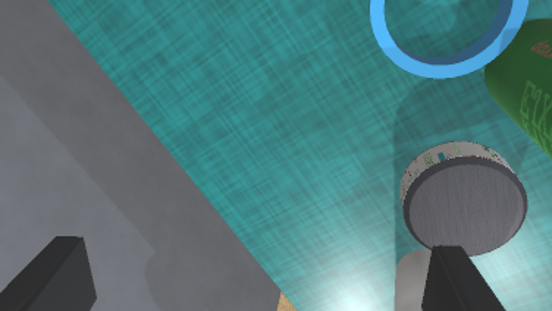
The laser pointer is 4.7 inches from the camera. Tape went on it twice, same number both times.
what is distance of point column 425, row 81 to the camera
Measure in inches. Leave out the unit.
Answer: 11.6
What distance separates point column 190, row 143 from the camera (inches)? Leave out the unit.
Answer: 13.9
